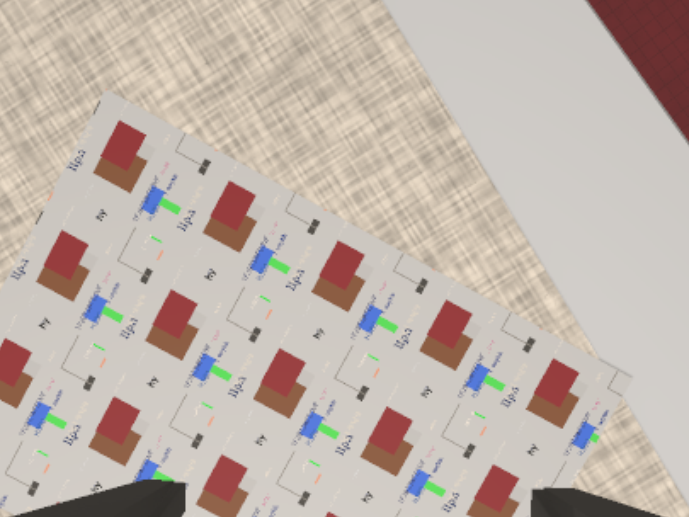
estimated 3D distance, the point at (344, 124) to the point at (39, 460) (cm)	22.6
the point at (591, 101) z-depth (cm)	38.5
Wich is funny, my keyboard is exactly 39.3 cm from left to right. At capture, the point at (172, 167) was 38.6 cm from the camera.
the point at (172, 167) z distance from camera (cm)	38.6
